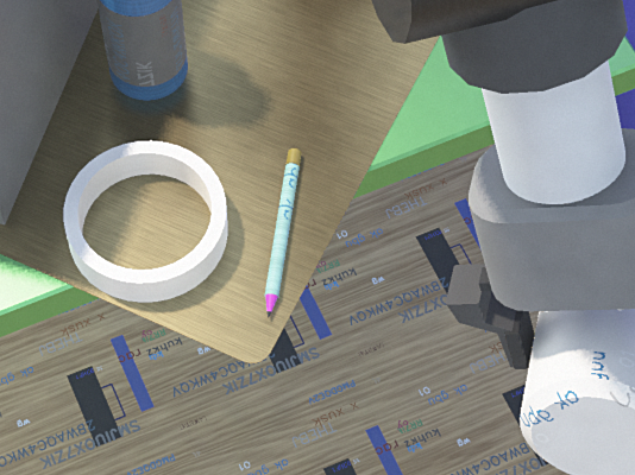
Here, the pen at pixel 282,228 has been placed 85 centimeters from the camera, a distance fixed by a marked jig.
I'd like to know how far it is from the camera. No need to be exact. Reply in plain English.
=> Depth: 85 centimeters.
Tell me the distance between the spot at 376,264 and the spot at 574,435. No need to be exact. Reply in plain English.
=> It comes to 102 centimeters.
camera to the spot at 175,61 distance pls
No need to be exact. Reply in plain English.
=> That's 88 centimeters.
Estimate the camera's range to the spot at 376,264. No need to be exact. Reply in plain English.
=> It's 171 centimeters away.
